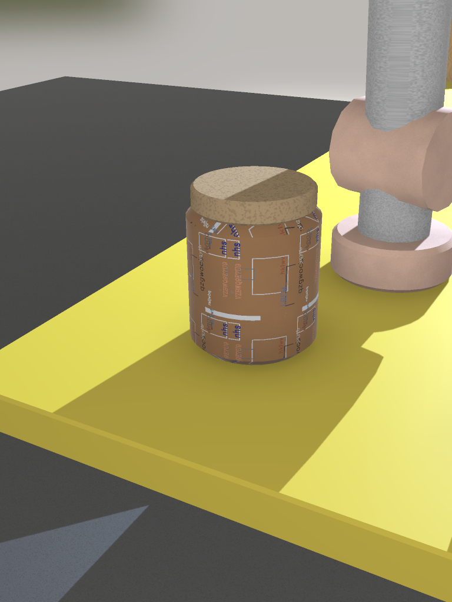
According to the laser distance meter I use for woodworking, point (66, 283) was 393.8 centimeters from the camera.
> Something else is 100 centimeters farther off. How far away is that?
493.8 centimeters.
